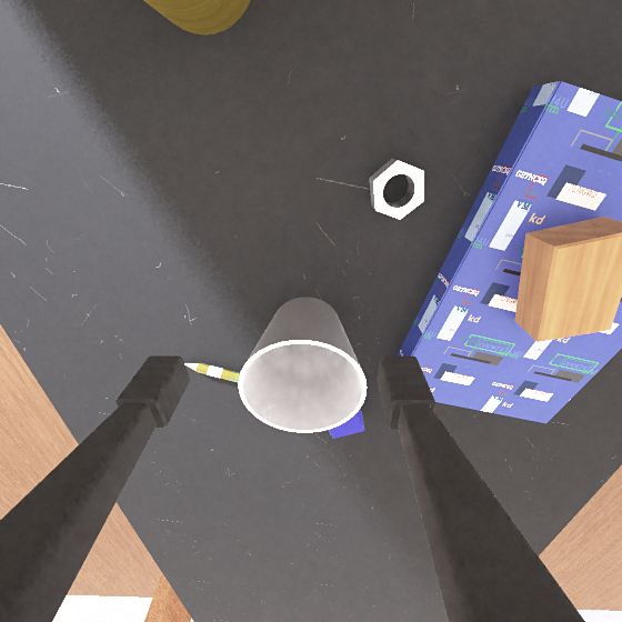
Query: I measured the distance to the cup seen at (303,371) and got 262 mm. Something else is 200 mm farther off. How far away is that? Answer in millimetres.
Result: 462 mm.
